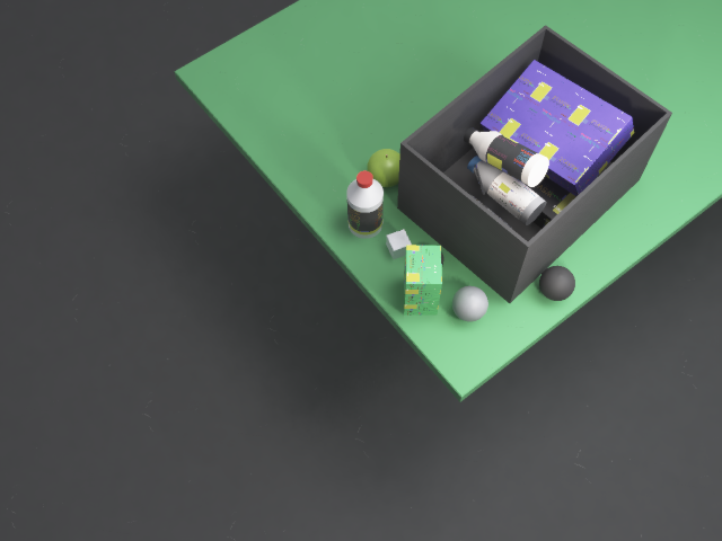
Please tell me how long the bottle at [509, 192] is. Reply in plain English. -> The true length of the bottle at [509, 192], not its pixel size, is 0.16 m.
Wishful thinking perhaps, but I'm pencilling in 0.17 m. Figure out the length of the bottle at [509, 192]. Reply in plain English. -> The span of the bottle at [509, 192] along its longest direction is 0.16 m.
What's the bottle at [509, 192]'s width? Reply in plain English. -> The width across the bottle at [509, 192] works out to 0.05 m.
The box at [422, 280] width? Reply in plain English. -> Width-wise, the box at [422, 280] comes in at 0.07 m.
